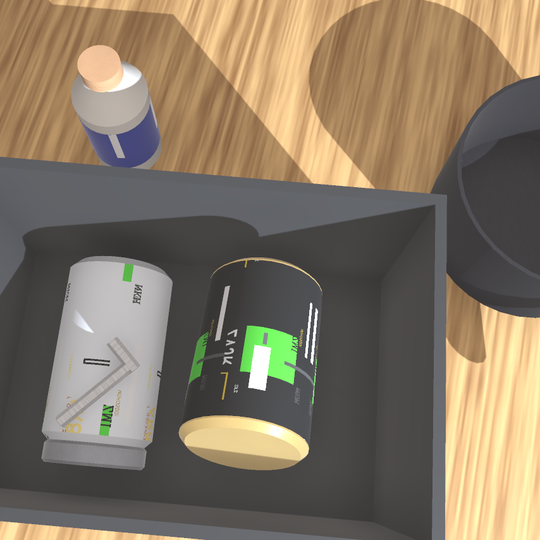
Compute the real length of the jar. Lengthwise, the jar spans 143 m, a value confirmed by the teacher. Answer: I think there's been a mix-up: it looks like 143 millimeters, not 143 m.
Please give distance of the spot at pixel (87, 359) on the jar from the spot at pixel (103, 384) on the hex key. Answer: About 23 millimeters
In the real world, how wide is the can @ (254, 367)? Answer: About 70 millimeters
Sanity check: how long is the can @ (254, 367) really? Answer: About 125 millimeters
